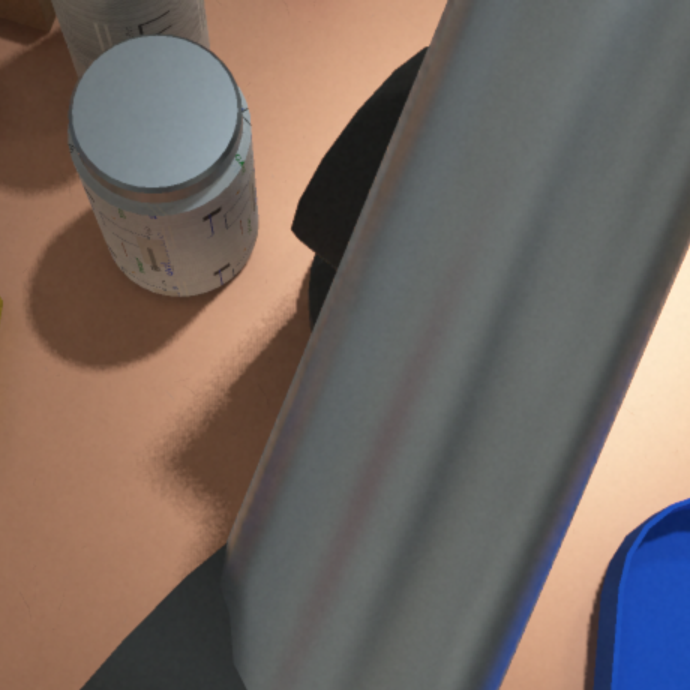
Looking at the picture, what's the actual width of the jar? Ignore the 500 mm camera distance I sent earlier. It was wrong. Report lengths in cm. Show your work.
Distance ≈ 59.2 cm
Edges: (78, 172), (253, 158)
Apparent span = √((253 − 78)² + (172 − 158)²) = 176 px
Focal length ≈ 1330 px
Real span = distance × apparent span / focal length = 59.2 × 176 / 1330 = 7.8 cm
